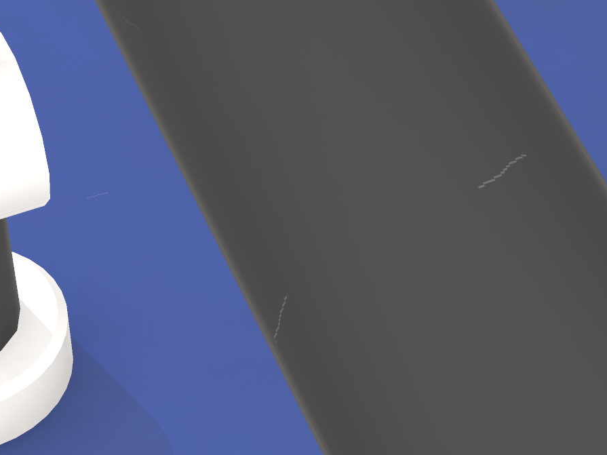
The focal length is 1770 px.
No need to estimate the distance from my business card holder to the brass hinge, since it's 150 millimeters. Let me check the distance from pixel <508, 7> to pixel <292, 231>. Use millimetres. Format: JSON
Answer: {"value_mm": 738}
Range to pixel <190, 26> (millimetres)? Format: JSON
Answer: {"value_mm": 264}
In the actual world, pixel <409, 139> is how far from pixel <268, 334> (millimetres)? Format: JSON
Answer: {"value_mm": 39}
